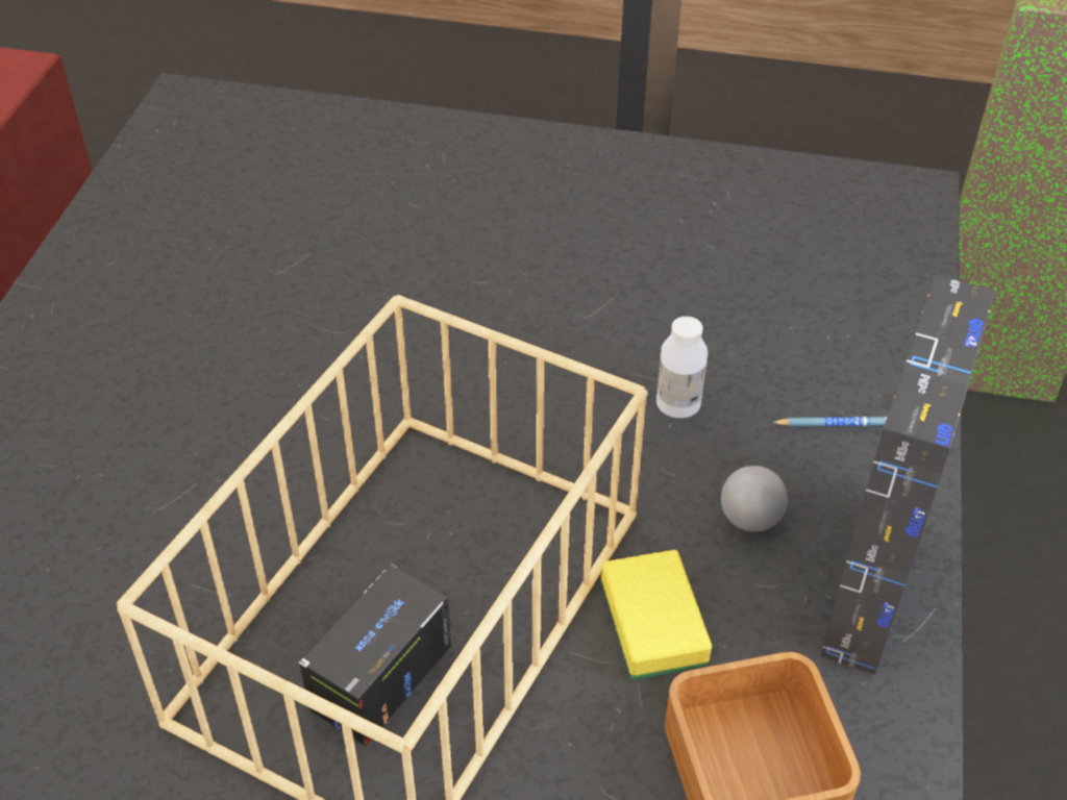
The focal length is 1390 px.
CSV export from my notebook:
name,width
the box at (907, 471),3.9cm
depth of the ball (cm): 102.6
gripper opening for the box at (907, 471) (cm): 3.9
